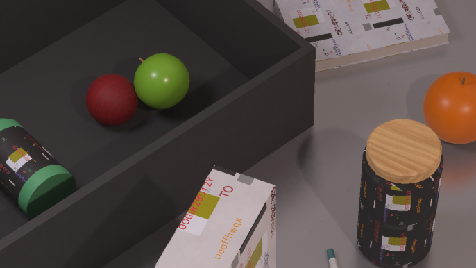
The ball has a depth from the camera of 4.9 ft.
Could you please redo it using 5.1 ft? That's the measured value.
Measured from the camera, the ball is 5.1 ft away.
